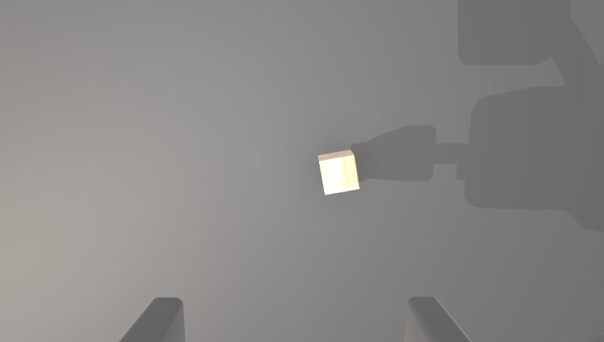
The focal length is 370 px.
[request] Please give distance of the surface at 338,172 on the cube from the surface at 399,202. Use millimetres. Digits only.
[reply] 76
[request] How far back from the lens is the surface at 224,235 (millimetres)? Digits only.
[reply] 356
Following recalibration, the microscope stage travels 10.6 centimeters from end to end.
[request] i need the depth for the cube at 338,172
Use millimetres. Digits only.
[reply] 312
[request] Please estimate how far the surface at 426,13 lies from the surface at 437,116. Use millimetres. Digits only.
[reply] 87
